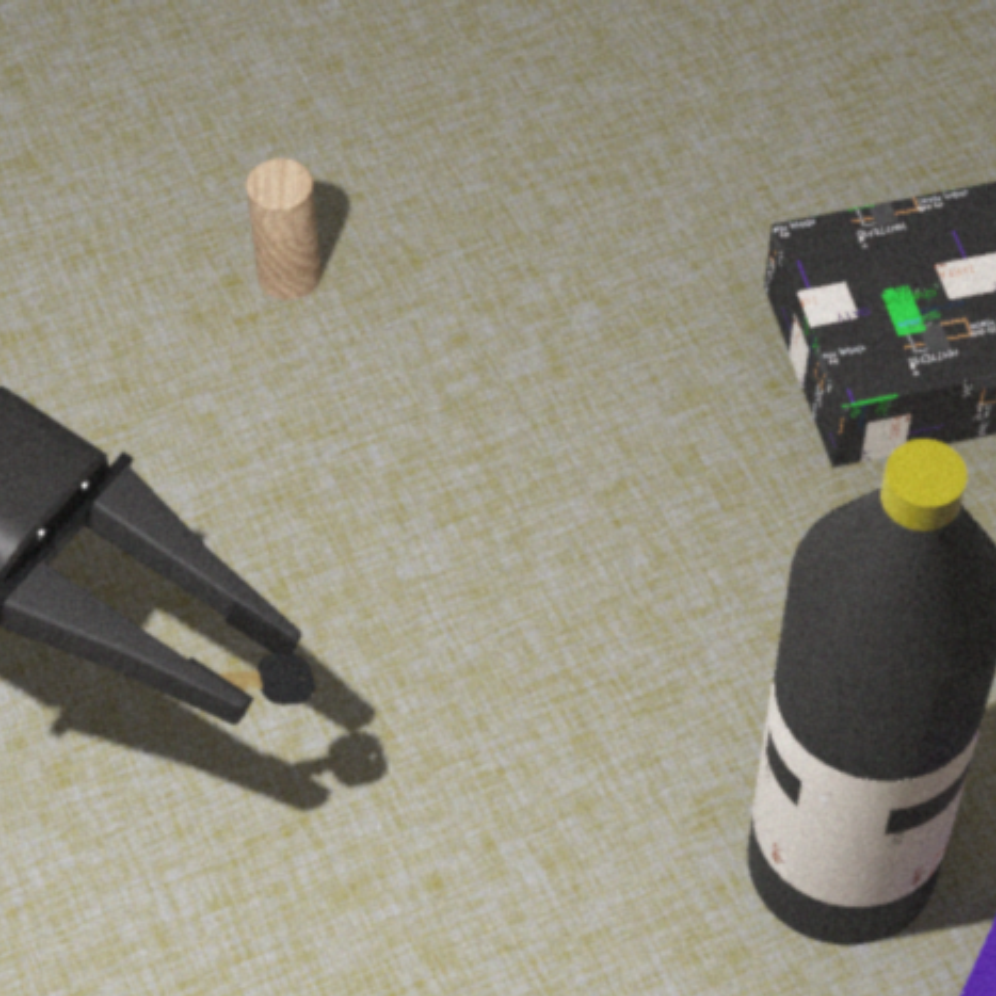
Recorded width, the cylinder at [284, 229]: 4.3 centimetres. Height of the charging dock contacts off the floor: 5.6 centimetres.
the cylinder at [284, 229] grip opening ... 4.3 centimetres
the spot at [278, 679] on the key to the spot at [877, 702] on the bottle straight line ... 35.7 centimetres
